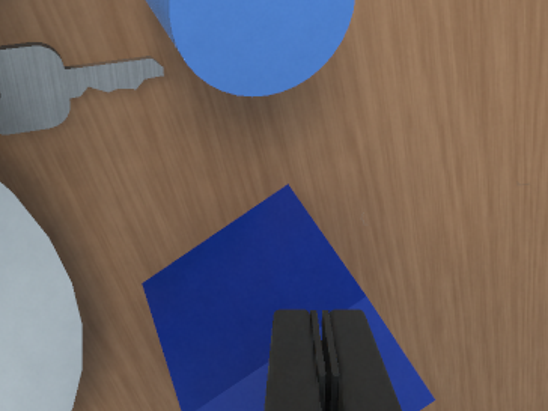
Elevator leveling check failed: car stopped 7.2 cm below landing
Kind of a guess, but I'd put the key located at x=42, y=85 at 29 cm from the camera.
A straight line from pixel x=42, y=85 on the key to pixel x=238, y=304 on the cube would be 8 cm long.
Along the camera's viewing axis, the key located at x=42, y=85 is 19 cm out.
